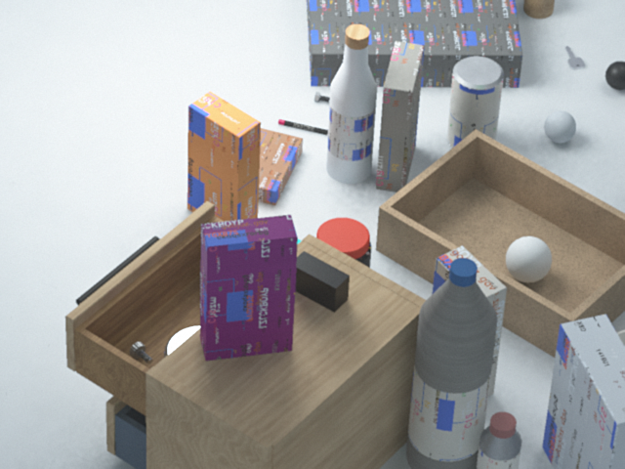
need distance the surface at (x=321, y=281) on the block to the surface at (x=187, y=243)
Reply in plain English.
As the crow flies, the surface at (x=321, y=281) on the block to the surface at (x=187, y=243) is 0.21 m.
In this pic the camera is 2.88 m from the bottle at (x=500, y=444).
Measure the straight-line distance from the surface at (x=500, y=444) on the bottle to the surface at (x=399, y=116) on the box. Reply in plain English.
From the surface at (x=500, y=444) on the bottle to the surface at (x=399, y=116) on the box it is 0.49 m.
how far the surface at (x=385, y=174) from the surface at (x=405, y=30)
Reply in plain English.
Measured in 3D, the distance from the surface at (x=385, y=174) to the surface at (x=405, y=30) is 0.25 m.
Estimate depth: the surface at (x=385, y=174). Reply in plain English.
Measured from the camera, the surface at (x=385, y=174) is 3.26 m away.
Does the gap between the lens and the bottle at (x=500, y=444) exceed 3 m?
No
